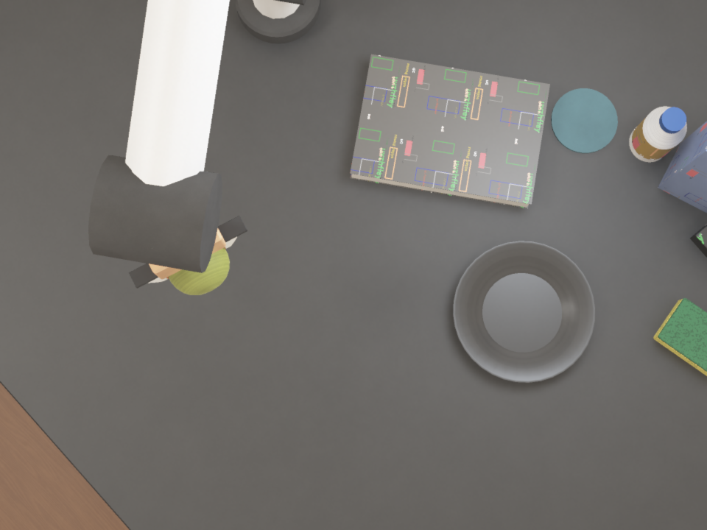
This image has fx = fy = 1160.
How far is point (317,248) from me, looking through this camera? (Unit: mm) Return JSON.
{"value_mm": 1511}

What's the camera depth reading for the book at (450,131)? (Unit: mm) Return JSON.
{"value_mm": 1500}

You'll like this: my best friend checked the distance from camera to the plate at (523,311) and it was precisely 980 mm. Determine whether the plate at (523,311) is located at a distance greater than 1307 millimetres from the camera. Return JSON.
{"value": false}

